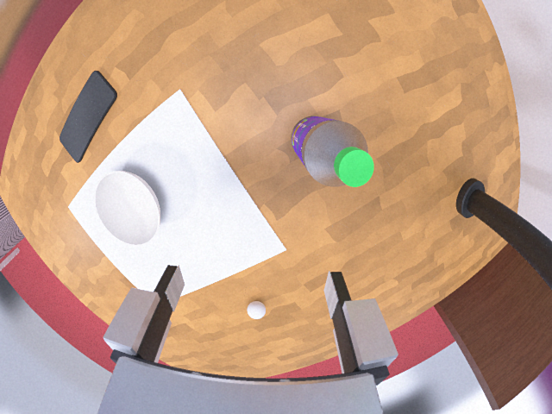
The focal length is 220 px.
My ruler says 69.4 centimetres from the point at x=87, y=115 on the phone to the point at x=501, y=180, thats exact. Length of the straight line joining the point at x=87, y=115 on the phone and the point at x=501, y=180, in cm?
69.4 centimetres.
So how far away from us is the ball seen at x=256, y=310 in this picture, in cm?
31.5 centimetres.
